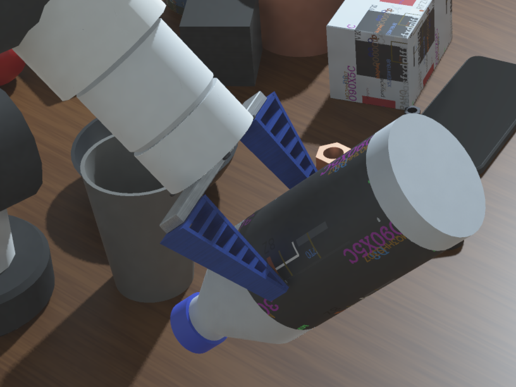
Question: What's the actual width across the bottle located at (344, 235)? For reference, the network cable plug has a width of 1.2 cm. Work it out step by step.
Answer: Distance from the camera ≈ 85.9 cm
Edges: (286, 191), (358, 302)
Span in the image = √((358 − 286)² + (302 − 191)²) = 132 px
Focal length ≈ 1750 px
True span = distance from the camera × span in the image / focal length = 85.9 × 132 / 1750 = 6.5 cm
